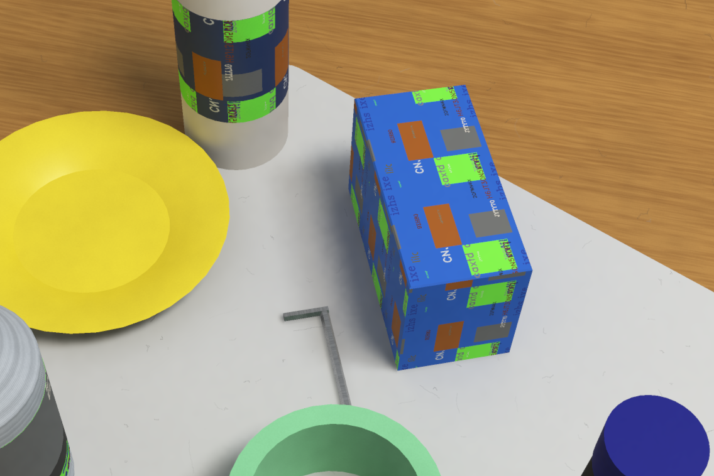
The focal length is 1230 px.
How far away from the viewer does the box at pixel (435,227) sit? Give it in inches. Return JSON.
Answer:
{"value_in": 23}
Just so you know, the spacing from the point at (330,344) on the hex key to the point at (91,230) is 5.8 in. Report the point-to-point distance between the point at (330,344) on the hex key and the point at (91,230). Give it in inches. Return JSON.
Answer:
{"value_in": 5.8}
